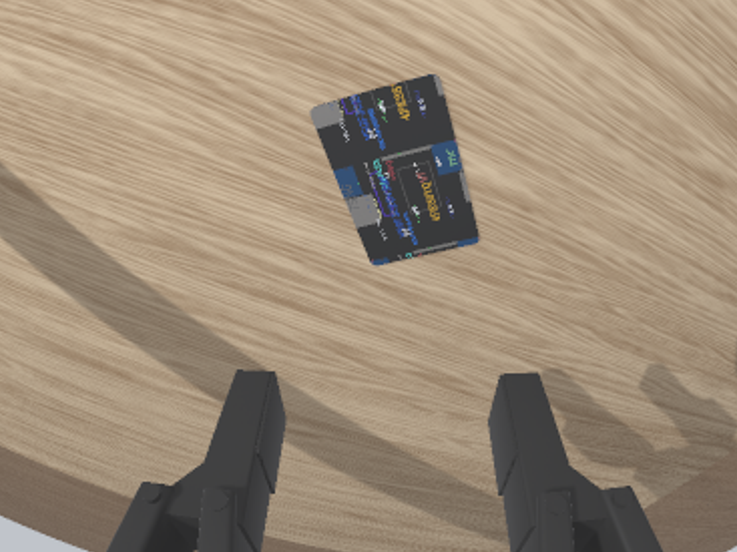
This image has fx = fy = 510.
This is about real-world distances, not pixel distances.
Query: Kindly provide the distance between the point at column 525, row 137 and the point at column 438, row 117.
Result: 0.038 m
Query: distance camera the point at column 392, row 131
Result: 0.202 m
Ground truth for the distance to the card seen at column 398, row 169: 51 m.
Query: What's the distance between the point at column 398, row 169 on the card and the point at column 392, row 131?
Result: 0.018 m
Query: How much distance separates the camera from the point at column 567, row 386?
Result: 0.311 m
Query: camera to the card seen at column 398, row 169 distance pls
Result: It looks closer to 0.213 m, so I'd double-check that 51 m.
